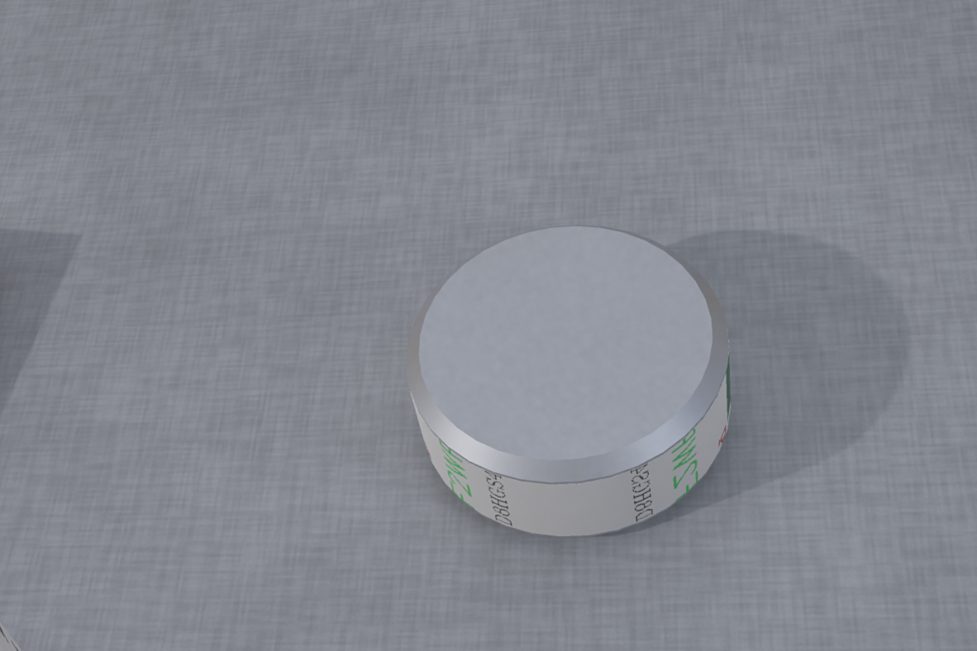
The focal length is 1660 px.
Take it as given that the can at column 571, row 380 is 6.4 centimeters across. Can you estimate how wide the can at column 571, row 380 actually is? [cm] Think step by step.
Actual size = 6.4 cm (as stated)
There's nothing to calculate: the width is 6.4 cm.
